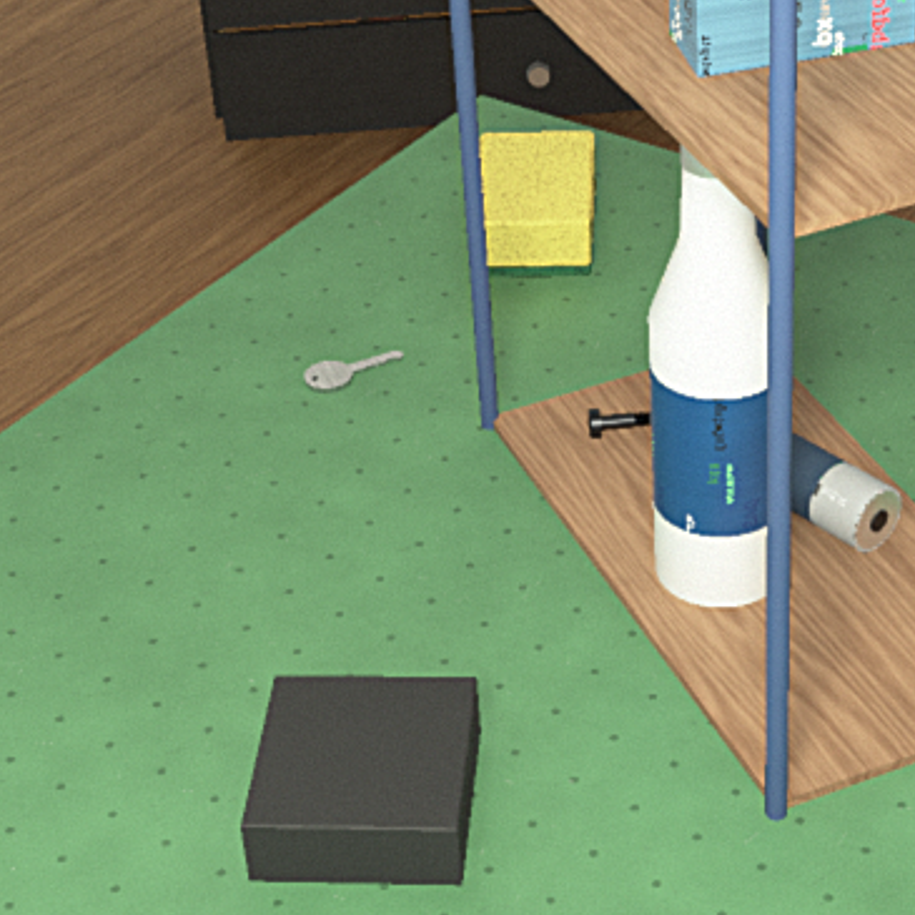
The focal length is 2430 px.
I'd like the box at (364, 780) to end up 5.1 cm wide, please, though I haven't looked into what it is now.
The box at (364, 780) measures 9.1 cm across.
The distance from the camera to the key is 127.1 cm.
